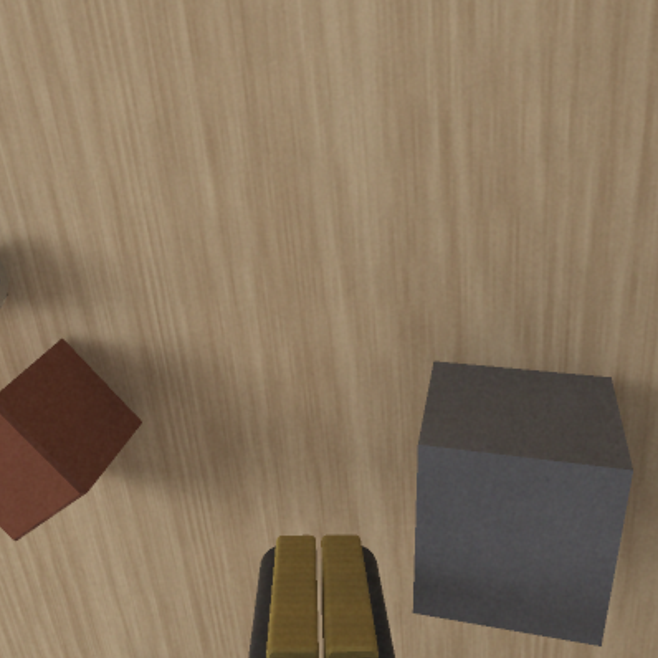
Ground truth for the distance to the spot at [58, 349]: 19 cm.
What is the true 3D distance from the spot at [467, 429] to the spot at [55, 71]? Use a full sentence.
Going straight from the spot at [467, 429] to the spot at [55, 71] covers 12 cm.
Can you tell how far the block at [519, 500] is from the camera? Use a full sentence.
Measured from the camera, the block at [519, 500] is 14.4 cm away.
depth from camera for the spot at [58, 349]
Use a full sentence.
The spot at [58, 349] sits 19 cm from the camera.
